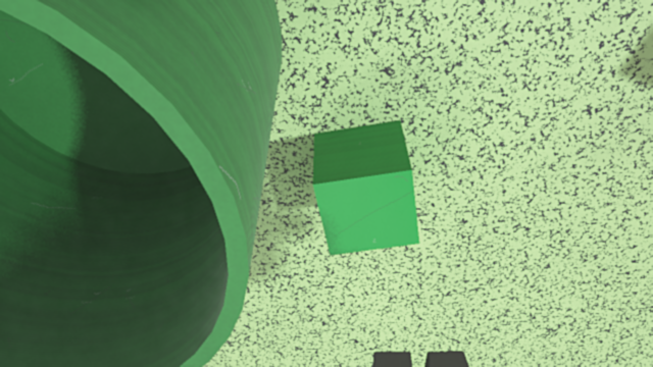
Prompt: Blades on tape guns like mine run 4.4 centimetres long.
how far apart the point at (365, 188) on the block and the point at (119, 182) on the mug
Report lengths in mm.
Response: Measured in 3D, the distance from the point at (365, 188) on the block to the point at (119, 182) on the mug is 72 mm.

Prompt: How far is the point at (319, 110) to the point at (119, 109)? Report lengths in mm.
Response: Taking depth into account, the point at (319, 110) and the point at (119, 109) are 55 mm apart.

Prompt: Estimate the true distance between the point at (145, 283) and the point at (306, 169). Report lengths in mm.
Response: In the real scene, the point at (145, 283) and the point at (306, 169) are separated by 62 mm, point to point.

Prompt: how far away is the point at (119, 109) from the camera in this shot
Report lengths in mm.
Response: The distance between the lens and the point at (119, 109) is 147 mm.

